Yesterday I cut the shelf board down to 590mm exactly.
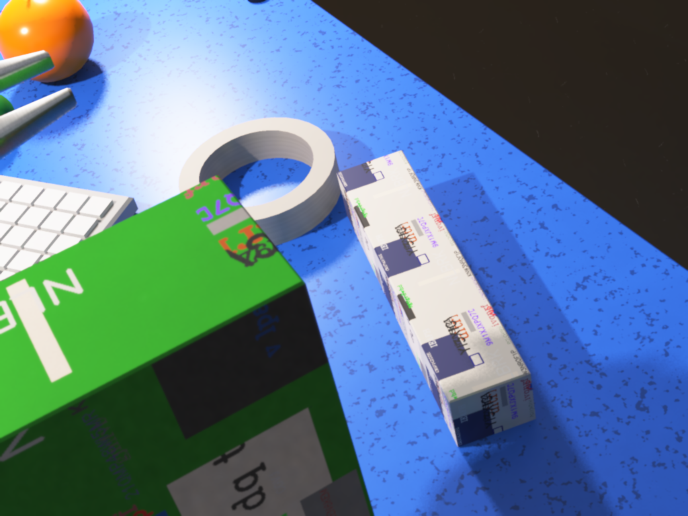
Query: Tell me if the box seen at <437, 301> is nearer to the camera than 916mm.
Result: yes
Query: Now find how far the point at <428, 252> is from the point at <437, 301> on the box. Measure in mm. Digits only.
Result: 38
